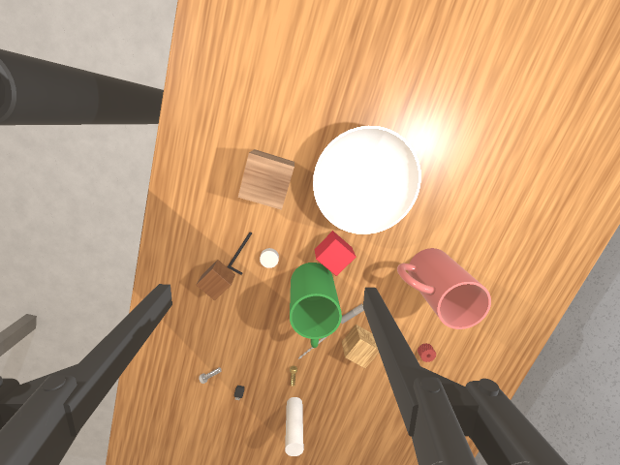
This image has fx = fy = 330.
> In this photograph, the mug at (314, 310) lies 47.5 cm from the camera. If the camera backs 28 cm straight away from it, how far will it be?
75.5 cm
